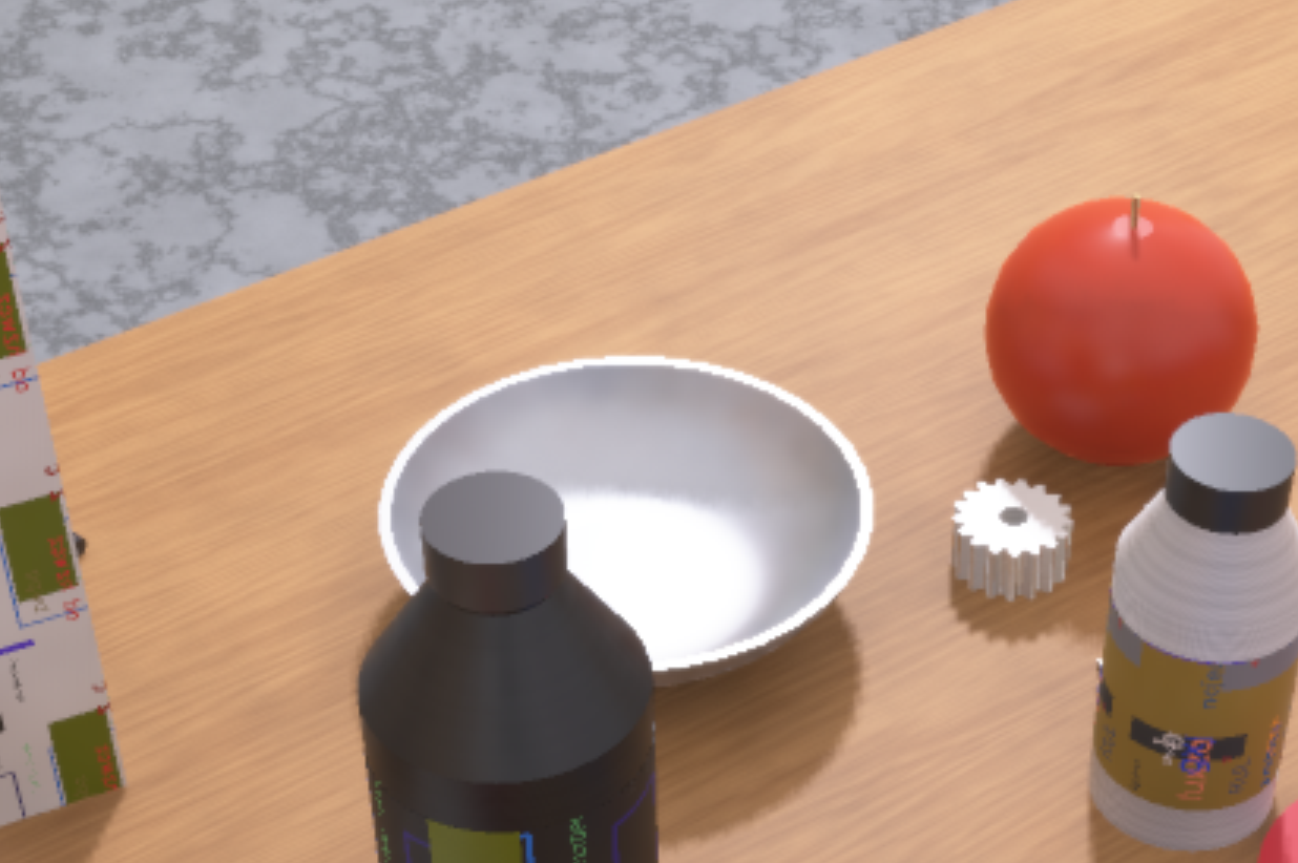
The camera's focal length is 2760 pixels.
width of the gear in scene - 3.4 centimetres
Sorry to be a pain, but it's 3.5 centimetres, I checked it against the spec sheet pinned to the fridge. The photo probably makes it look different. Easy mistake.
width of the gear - 3.5 centimetres
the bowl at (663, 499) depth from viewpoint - 83 centimetres
